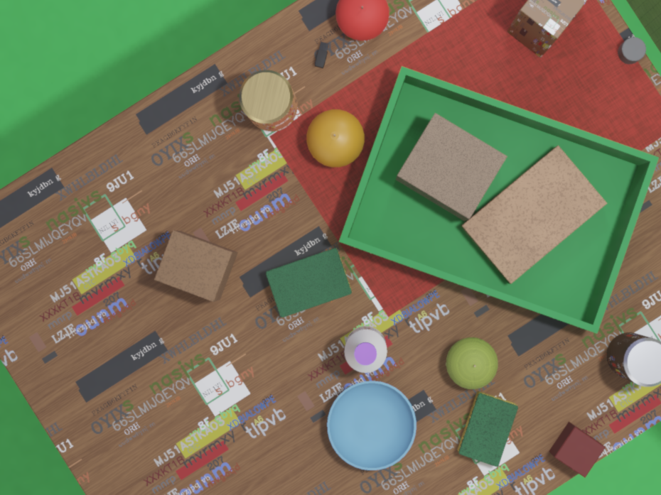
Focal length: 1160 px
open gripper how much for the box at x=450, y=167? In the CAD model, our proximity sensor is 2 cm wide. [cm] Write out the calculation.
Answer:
Distance from the camera ≈ 160.6 cm
Endpoints: (415, 146), (486, 189)
Apparent span = √((486 − 415)² + (189 − 146)²) = 83 px
Actual span = distance from the camera × apparent span ÷ focal length = 160.6 × 83 ÷ 1160 = 11.5 cm
